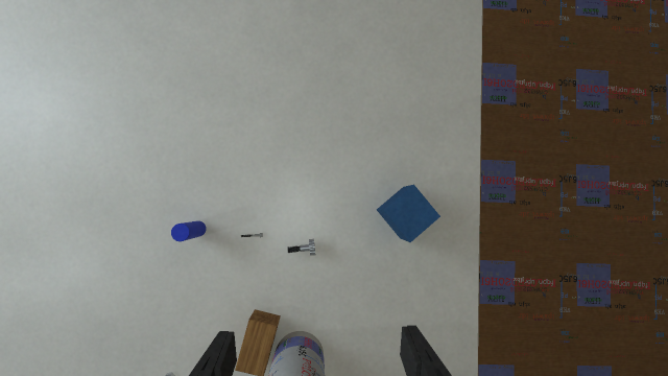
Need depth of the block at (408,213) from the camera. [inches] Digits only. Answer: 13.4
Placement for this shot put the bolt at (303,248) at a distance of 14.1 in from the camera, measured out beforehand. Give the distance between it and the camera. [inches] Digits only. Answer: 14.1
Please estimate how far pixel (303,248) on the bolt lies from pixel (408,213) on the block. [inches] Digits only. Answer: 5
